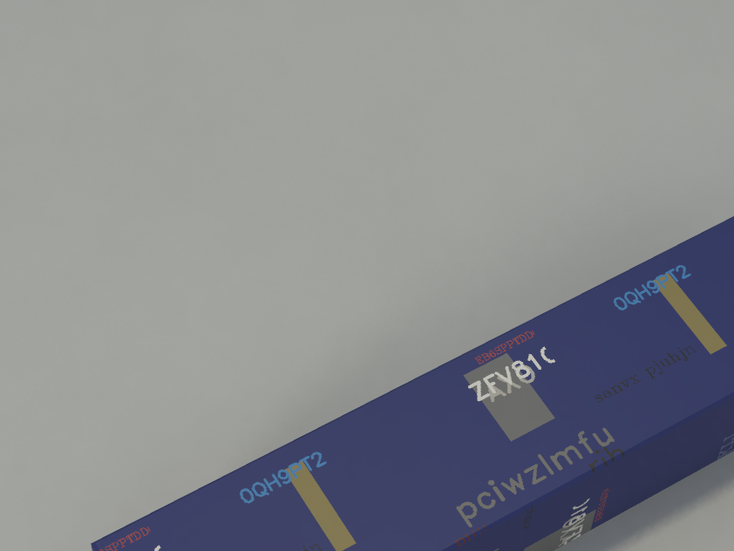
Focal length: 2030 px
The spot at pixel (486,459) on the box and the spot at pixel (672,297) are 0.066 m apart.
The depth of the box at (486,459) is 0.472 m.
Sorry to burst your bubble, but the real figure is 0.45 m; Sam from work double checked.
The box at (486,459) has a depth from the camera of 0.45 m.
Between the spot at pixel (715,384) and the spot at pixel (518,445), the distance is 0.049 m.
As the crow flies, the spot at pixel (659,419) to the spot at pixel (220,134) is 0.152 m.
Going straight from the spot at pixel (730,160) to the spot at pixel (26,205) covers 0.186 m.
